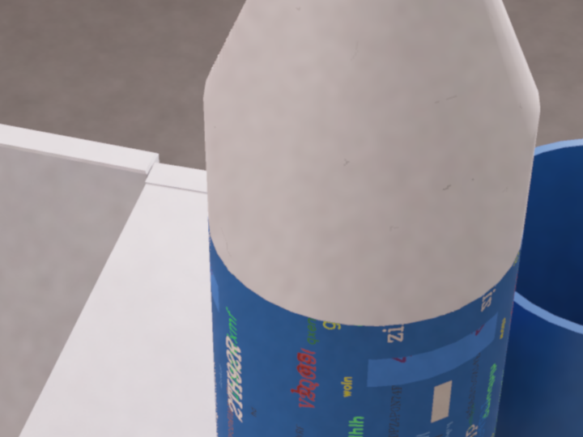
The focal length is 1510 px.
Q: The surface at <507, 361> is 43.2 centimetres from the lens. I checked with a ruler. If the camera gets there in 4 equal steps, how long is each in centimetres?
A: It works out to 10.8 centimetres.
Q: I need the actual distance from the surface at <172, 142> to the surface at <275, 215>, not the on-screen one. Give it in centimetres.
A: It comes to 201.1 centimetres.
